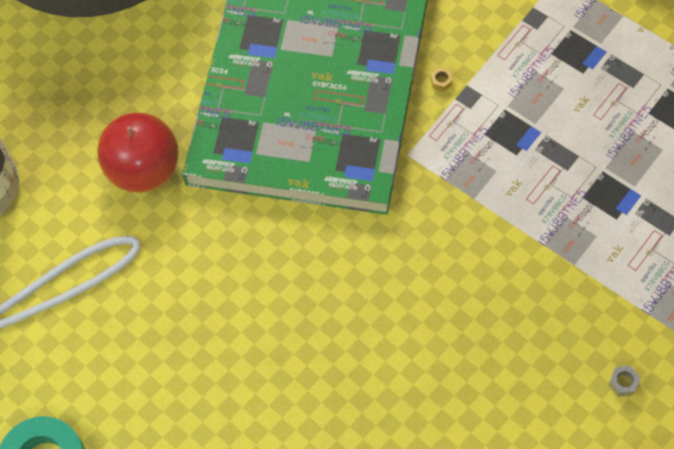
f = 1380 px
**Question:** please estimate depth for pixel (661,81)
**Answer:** Pixel (661,81) sits about 43.6 inches away.

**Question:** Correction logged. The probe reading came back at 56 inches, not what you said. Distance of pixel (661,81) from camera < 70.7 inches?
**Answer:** yes

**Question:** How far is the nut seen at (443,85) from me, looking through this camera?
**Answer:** 55.9 inches.

